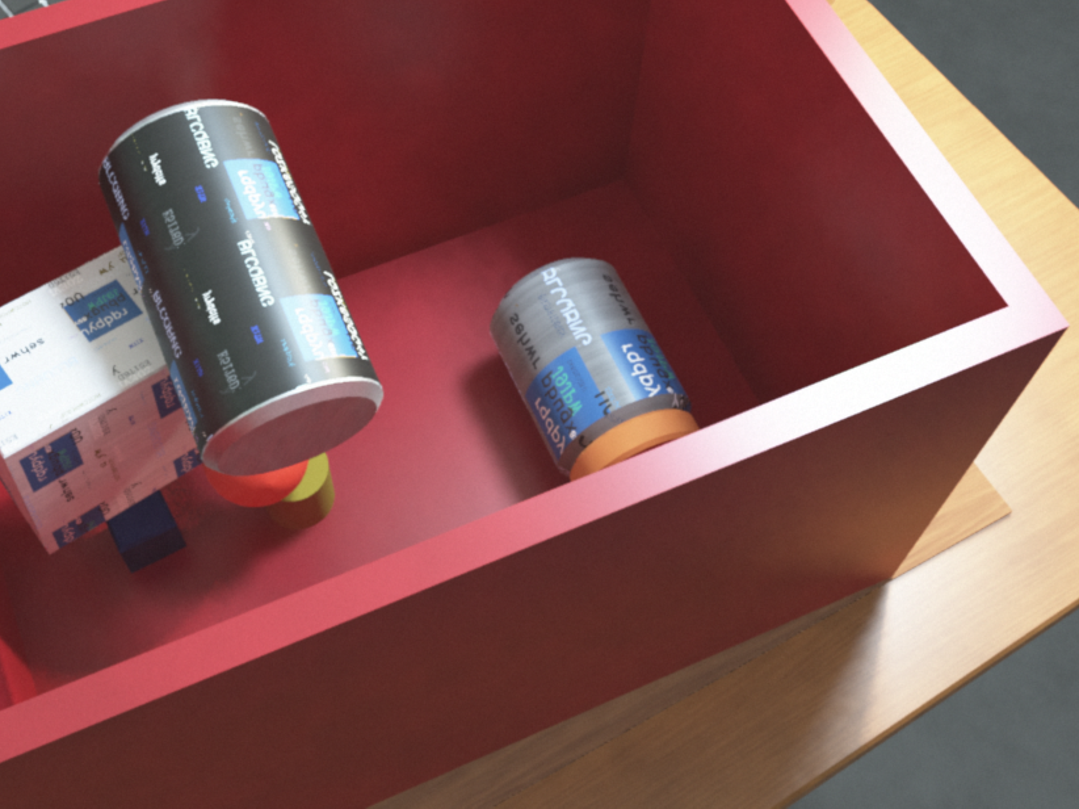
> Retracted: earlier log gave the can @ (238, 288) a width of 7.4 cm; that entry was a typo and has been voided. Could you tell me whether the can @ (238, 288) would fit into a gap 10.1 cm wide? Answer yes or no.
Yes.
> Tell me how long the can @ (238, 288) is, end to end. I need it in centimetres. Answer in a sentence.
I make the can @ (238, 288) about 13.2 cm.
